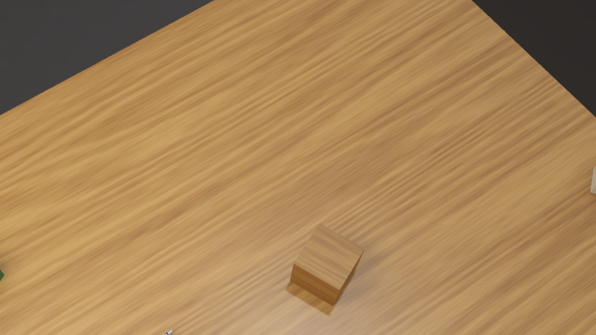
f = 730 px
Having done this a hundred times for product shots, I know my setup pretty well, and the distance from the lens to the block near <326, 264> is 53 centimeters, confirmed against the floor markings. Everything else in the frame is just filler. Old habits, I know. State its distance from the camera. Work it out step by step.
Distance = 53.0 cm (as stated)
Answer: 53.0 cm
